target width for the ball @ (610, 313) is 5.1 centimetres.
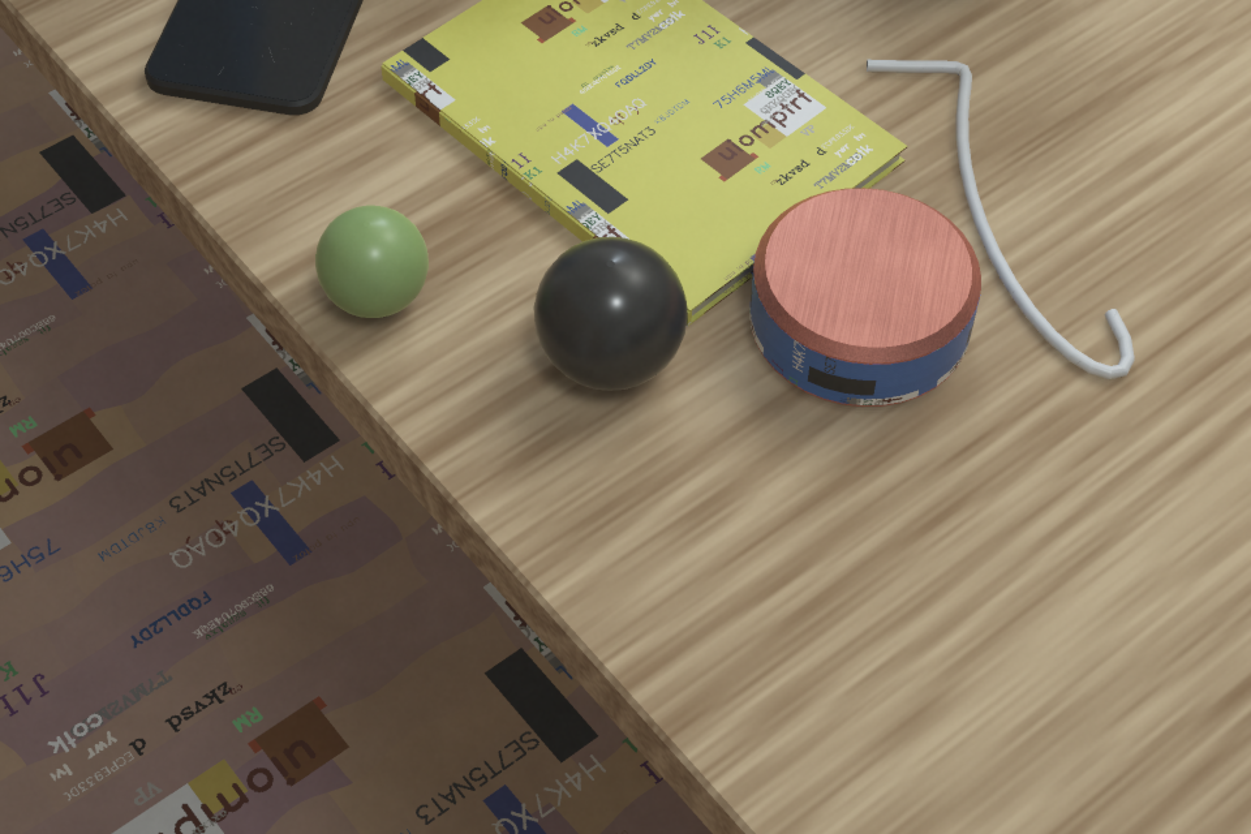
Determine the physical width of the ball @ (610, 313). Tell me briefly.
5.5 centimetres or so.
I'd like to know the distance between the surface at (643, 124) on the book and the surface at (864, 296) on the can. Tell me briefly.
Roughly 14 centimetres in a straight line.
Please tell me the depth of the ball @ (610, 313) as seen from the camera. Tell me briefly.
71.2 centimetres.
